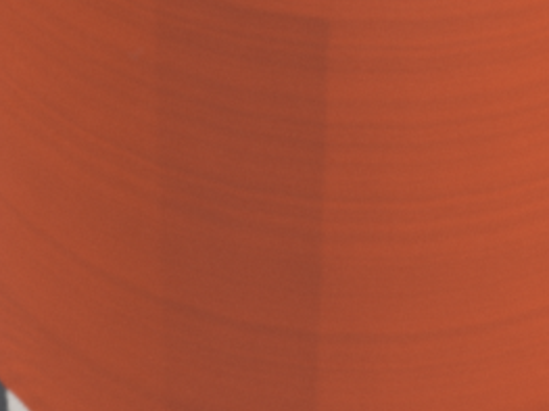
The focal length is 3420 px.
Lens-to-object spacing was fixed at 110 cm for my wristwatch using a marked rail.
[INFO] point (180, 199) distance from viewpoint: 30 cm
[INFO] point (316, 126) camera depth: 29 cm
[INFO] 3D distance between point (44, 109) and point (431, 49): 4 cm
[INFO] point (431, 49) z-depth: 28 cm
